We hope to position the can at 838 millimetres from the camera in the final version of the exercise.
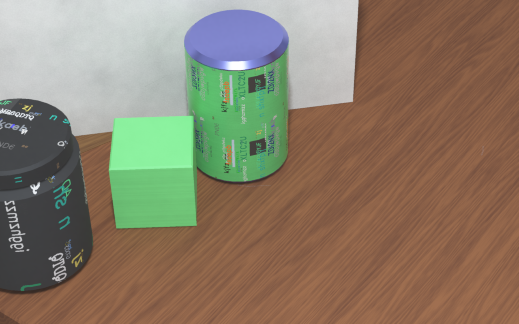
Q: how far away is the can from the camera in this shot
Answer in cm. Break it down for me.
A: Physical size ≈ 7.2 cm
Opposite edges: (187, 96), (288, 96)
Apparent size = 288 − 187 = 101 px
Focal length ≈ 1100 px
Distance from the camera = focal length × physical size / apparent size = 1100 × 7.2 / 101 = 78.4 cm
